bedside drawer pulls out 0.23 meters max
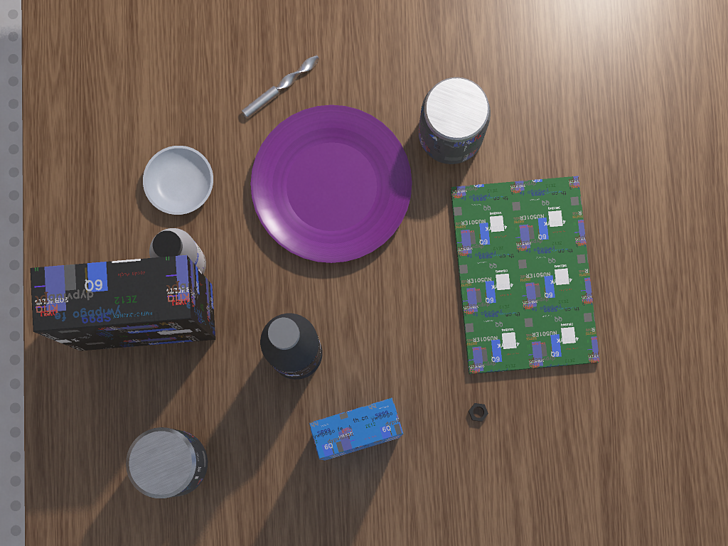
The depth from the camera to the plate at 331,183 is 1.55 meters.
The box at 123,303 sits 1.32 meters from the camera.
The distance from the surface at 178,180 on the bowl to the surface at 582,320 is 0.49 meters.
